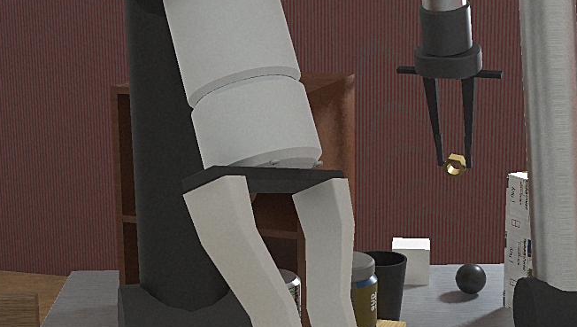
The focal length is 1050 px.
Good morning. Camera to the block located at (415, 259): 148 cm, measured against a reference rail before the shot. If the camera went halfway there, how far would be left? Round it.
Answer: 74 cm
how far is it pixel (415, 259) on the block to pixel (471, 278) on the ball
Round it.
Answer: 9 cm
